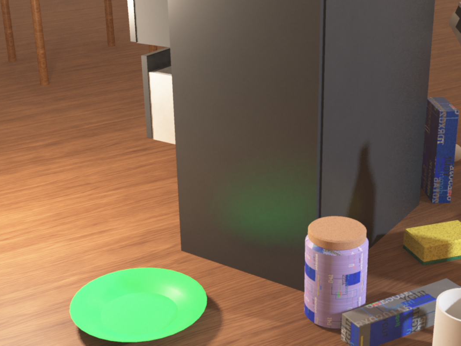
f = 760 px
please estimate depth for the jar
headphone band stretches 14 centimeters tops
104 centimeters

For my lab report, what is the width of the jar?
8 centimeters

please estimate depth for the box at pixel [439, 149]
141 centimeters

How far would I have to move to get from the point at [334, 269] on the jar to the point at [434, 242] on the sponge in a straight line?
28 centimeters

